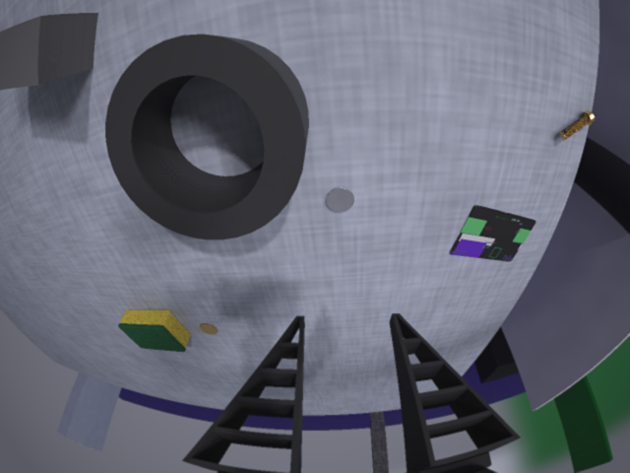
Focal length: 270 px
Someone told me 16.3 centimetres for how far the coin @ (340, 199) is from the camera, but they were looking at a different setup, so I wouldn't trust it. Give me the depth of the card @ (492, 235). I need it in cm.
20.8

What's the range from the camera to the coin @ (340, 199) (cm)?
19

